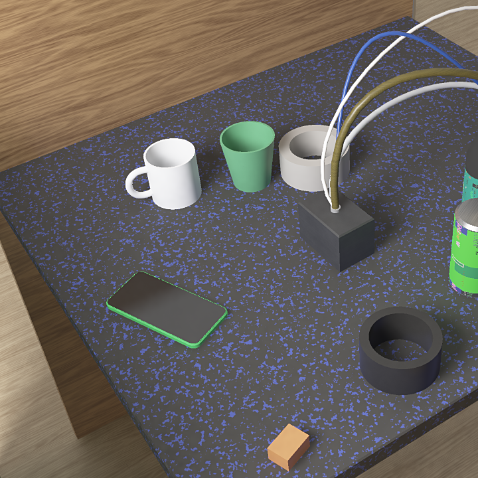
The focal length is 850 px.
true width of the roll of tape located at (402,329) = 9.5 cm
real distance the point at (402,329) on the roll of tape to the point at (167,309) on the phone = 30.8 cm
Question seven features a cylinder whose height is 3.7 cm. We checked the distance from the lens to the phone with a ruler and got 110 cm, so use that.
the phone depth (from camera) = 110 cm
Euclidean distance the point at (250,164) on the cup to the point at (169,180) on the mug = 12 cm
